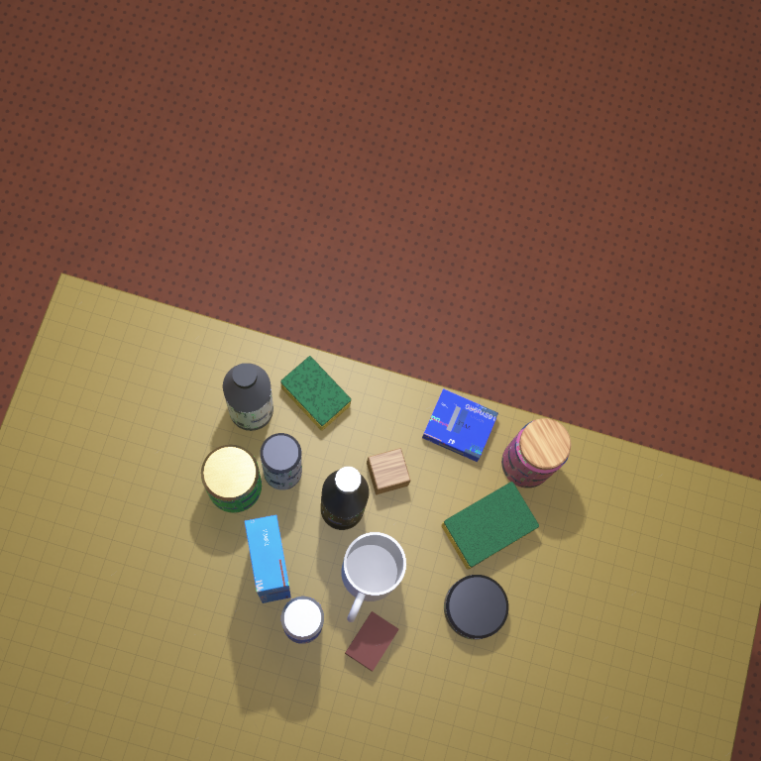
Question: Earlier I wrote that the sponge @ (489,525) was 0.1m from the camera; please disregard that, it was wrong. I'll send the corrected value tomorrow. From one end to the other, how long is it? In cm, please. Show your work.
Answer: Depth ≈ 156.5 cm
Endpoints: (453, 546), (525, 503)
Apparent size = √((525 − 453)² + (546 − 503)²) = 84 px
Focal length ≈ 1150 px
Physical size = depth × apparent size ÷ focal length = 156.5 × 84 ÷ 1150 = 11.4 cm
